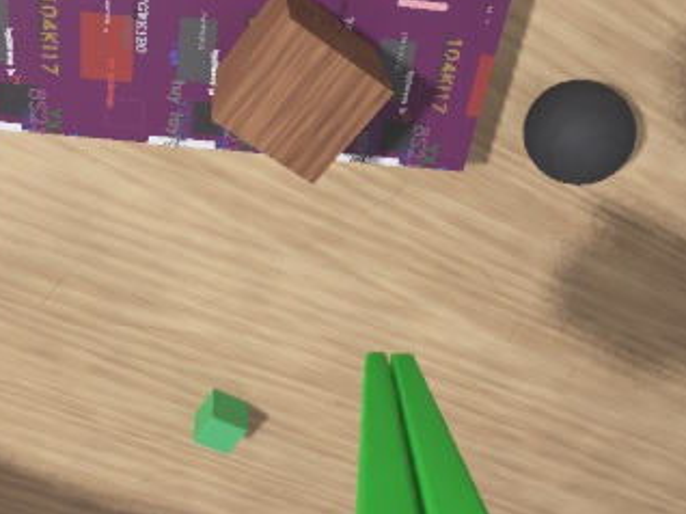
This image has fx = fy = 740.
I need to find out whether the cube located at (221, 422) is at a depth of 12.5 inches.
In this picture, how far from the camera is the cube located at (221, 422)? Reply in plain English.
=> That's 15.1 inches.
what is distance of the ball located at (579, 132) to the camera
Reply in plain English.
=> Roughly 11.2 inches.
